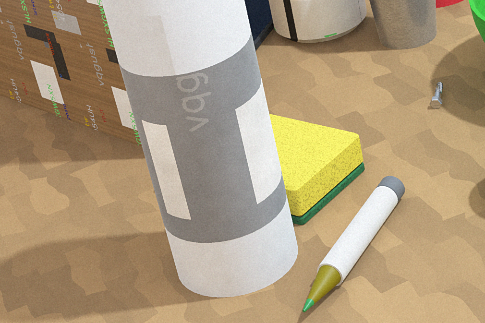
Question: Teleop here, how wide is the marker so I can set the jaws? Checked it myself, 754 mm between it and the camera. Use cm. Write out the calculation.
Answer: Depth = 75.4 cm (your figure)
Edges: (339, 237), (362, 253)
Apparent size = √((362 - 339)² + (253 - 237)²) = 28 px
Focal length ≈ 1260 px
Physical size = depth · apparent size / focal length = 75.4 · 28 / 1260 = 1.7 cm
